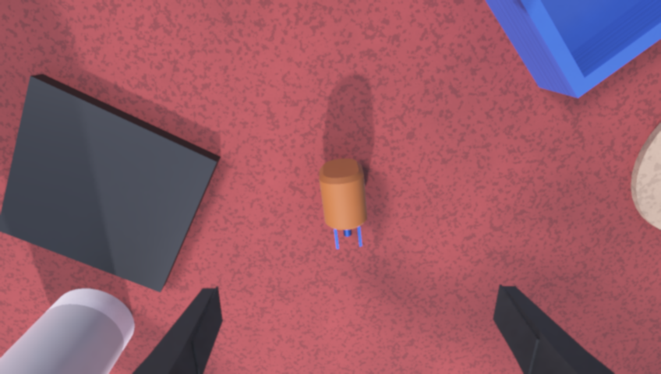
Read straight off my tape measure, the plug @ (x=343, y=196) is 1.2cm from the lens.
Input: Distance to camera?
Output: That 1.2cm doesn't fit this picture. I'd estimate 18.7cm.
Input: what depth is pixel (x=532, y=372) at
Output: 11cm
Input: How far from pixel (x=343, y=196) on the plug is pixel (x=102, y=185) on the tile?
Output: 13.4cm
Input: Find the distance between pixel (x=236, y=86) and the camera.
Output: 19.8cm
